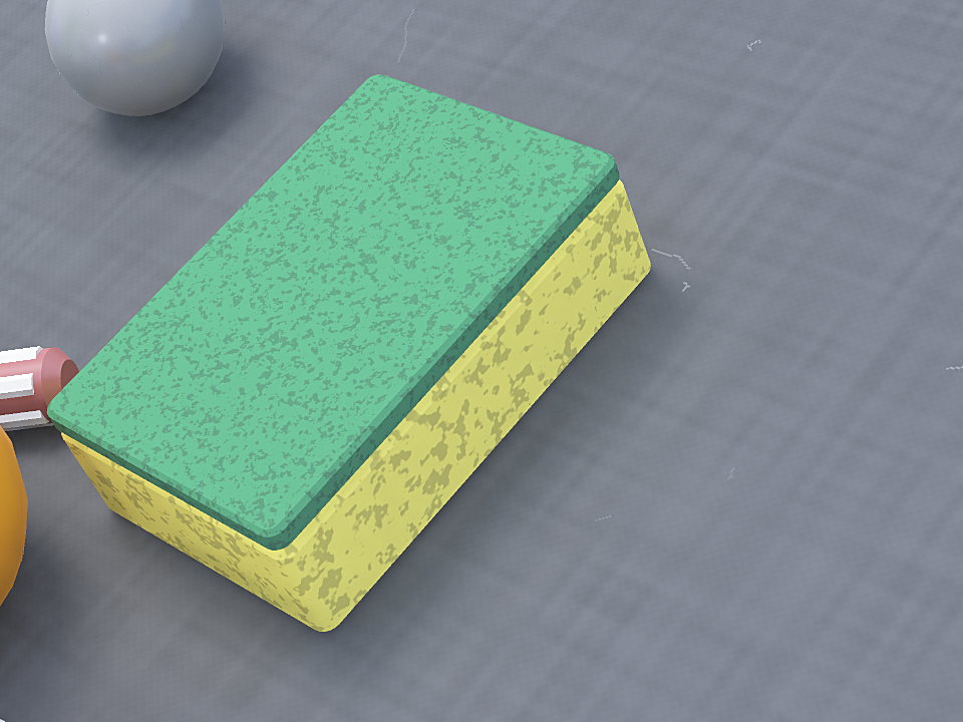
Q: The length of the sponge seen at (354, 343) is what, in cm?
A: 11 cm
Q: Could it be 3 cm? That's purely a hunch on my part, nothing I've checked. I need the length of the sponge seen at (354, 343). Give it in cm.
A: 11 cm
